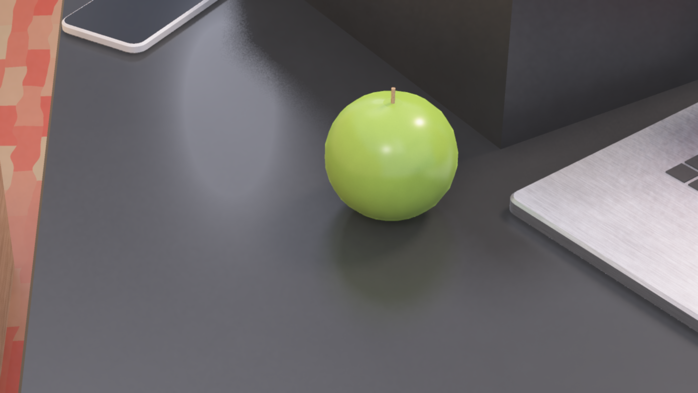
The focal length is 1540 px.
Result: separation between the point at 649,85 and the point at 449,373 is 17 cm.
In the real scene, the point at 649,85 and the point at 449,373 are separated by 17 cm, point to point.
